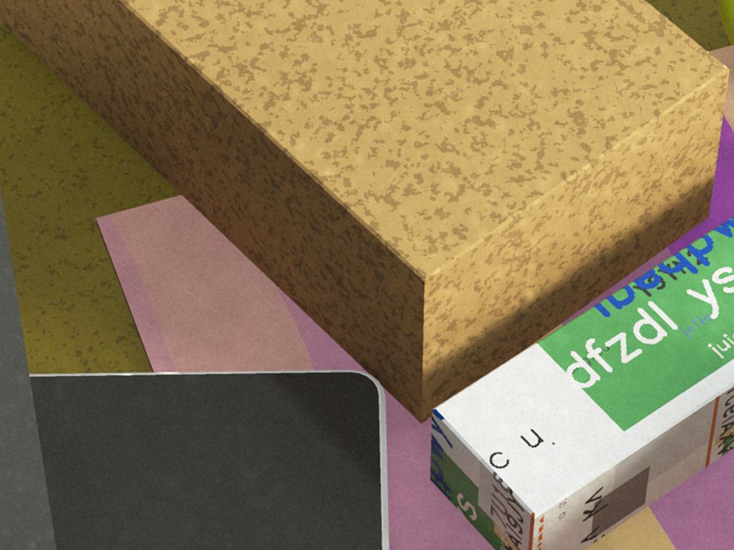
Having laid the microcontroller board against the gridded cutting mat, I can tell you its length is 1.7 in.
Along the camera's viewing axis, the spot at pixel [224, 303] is 38.1 in out.
